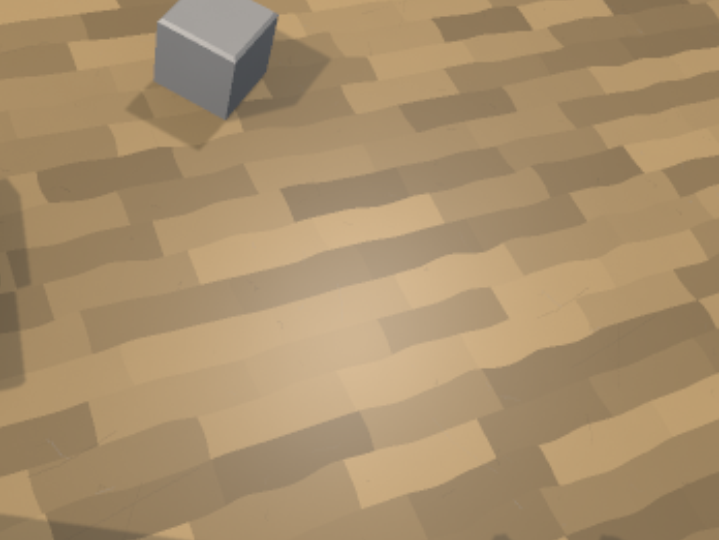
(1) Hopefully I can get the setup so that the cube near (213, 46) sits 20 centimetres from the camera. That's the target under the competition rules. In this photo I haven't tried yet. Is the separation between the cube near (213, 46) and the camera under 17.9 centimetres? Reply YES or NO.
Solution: NO
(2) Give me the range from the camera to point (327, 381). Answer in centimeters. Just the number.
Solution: 24.2
